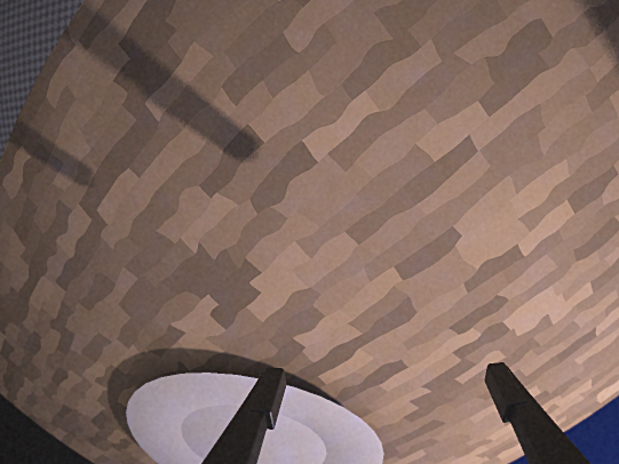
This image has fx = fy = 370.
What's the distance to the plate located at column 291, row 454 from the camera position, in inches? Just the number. 11.4
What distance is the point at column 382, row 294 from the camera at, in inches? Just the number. 8.3
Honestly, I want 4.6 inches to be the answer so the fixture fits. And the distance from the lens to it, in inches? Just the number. 8.3
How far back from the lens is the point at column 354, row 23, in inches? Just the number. 5.8
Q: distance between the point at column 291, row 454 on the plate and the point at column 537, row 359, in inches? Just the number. 8.8
